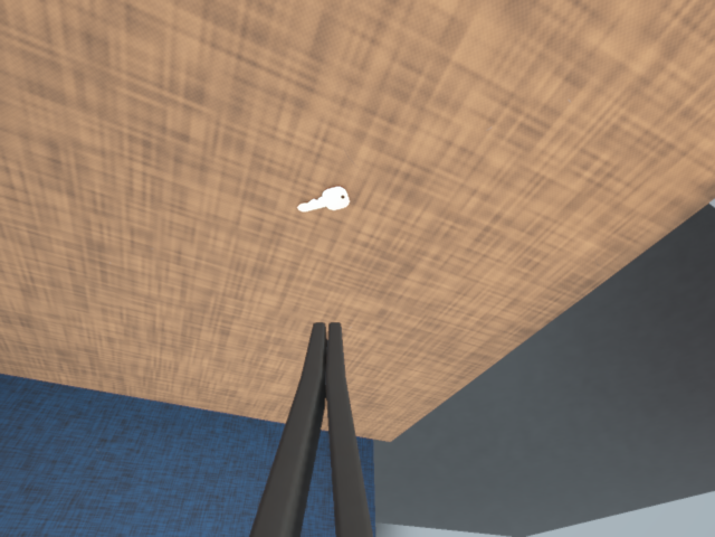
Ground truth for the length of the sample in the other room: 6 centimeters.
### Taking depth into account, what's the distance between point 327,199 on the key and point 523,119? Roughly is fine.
about 14 centimeters

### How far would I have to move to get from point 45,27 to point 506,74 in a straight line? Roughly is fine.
about 26 centimeters

